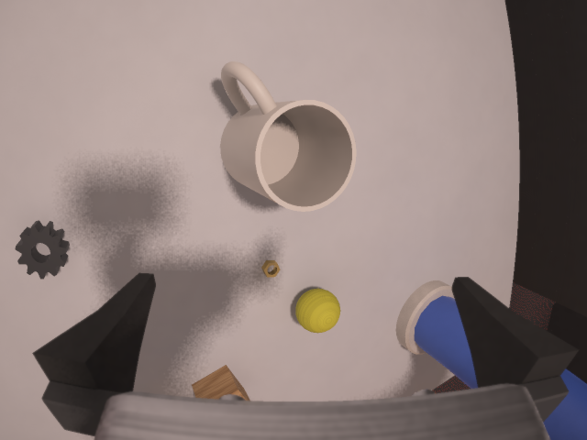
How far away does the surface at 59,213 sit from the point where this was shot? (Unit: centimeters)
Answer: 23.5 cm
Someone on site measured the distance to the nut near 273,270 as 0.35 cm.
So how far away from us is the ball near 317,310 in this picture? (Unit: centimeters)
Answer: 30.8 cm
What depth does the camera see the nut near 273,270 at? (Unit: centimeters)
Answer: 0.35 cm can't be right. It looks like about 31.9 cm.
